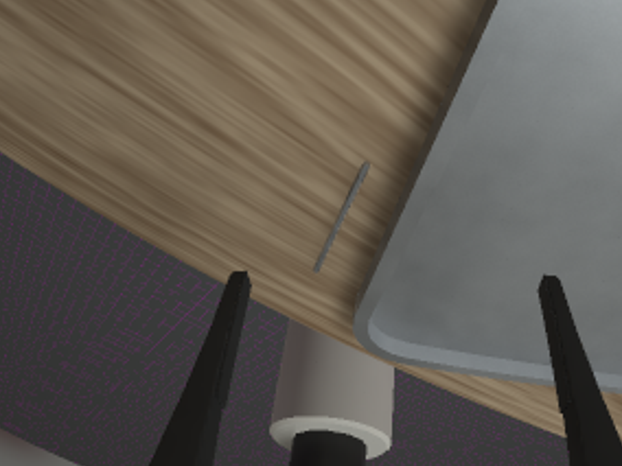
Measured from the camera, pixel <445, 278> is 0.229 m away.
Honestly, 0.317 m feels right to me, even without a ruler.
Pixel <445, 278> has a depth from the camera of 0.229 m.
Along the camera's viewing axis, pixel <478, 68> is 0.141 m out.
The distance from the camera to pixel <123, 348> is 1.852 m.
